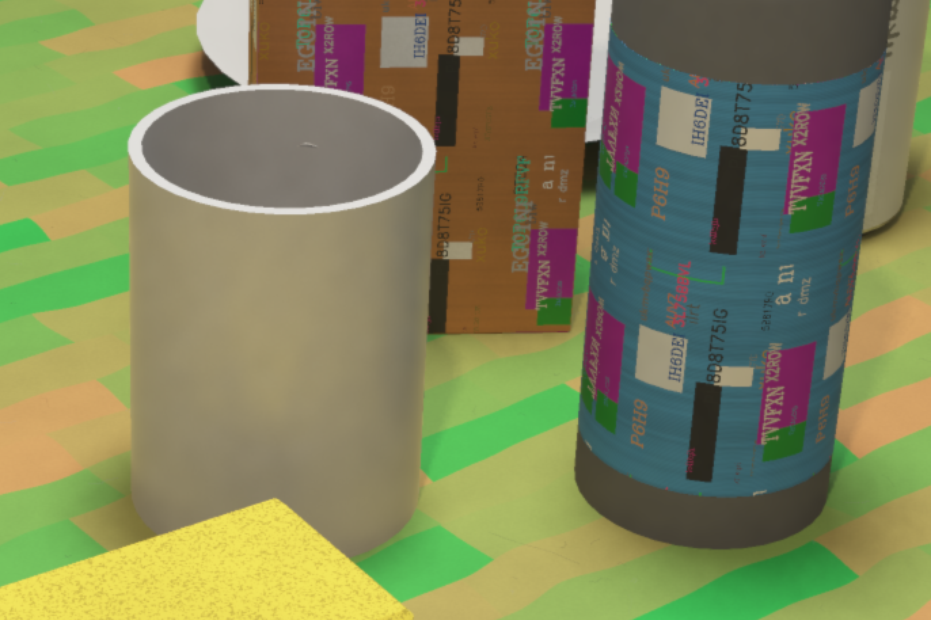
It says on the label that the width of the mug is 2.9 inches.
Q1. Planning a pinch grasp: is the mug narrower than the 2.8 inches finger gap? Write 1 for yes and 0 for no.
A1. 0

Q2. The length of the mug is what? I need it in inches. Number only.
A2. 4.3

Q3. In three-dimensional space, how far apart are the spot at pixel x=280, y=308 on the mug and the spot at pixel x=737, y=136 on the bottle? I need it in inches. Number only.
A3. 4.6

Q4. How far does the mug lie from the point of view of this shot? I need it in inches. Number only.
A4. 26.1

